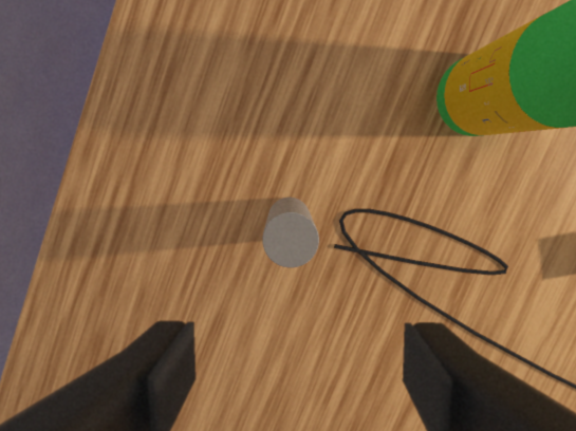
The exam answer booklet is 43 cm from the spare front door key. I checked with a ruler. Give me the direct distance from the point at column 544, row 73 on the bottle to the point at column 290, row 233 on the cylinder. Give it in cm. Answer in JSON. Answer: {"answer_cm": 13.4}
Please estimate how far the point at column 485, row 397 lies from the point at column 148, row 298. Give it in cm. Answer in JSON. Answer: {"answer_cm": 27.3}
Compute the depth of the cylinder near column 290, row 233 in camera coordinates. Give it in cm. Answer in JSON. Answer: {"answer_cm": 22.4}
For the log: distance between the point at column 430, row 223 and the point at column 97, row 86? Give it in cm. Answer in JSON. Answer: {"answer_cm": 24.8}
